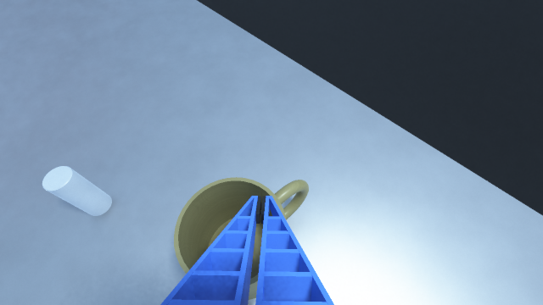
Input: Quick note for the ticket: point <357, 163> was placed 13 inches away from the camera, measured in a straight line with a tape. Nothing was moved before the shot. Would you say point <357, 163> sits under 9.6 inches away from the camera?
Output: no
